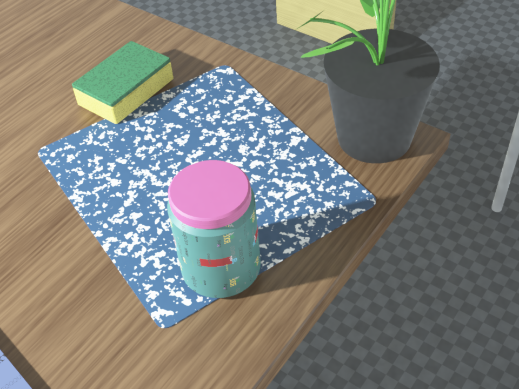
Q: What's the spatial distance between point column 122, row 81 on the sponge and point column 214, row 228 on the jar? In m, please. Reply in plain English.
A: About 0.344 metres apart.
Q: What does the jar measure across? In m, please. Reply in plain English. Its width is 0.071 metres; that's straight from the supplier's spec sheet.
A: It's 0.071 metres, as stated.
